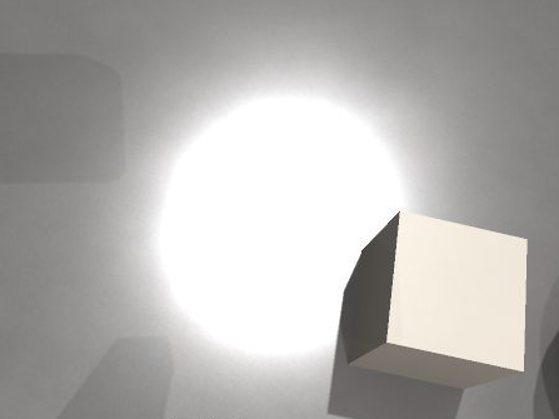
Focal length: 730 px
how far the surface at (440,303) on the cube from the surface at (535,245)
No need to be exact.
7 cm
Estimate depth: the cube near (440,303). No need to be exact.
20 cm
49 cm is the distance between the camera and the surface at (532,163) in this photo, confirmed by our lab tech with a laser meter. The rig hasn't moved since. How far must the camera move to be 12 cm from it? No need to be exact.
37 cm
